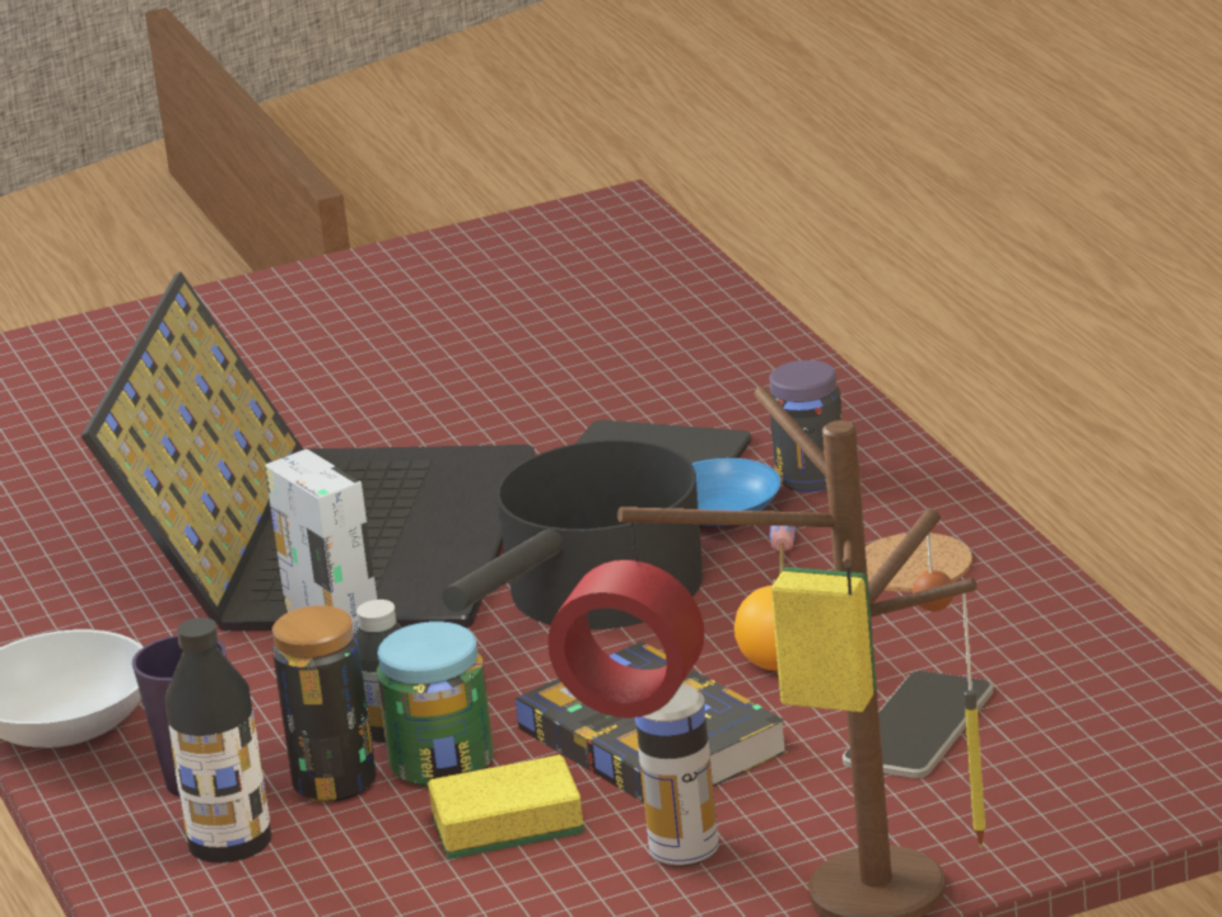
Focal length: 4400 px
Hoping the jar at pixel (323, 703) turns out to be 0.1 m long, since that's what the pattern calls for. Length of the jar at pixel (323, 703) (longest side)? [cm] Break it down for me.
Depth: about 345.7 cm
Endpoints: (309, 606), (337, 800)
Size in pixels = sqrt((337 - 309)^2 + (800 - 606)^2) = 196 px
Actual size = depth * size in pixels / focal length = 345.7 * 196 / 4400 = 15.4 cm
